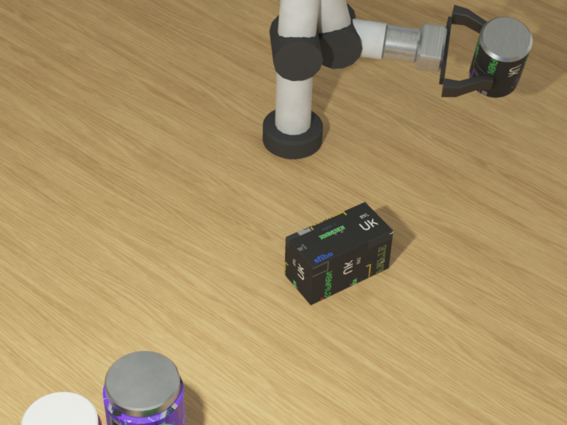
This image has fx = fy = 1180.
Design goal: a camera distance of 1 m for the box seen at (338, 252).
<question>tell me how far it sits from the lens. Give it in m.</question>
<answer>1.5 meters.</answer>
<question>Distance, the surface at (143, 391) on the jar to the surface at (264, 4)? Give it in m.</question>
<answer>0.94 meters.</answer>
